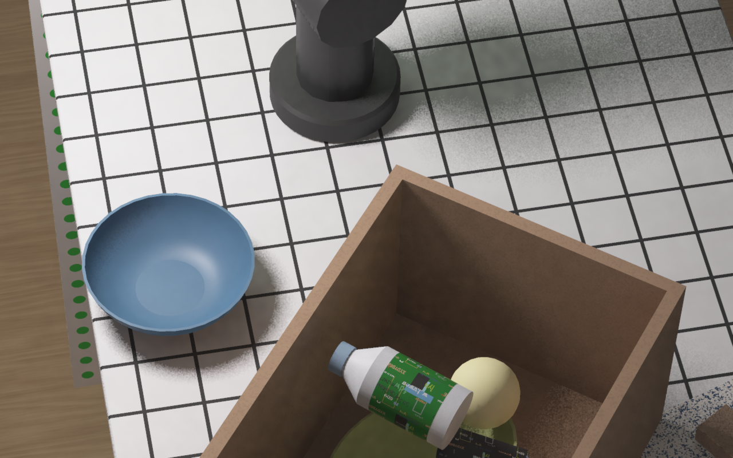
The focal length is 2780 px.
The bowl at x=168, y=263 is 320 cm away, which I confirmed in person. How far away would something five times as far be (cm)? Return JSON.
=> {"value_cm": 1600}
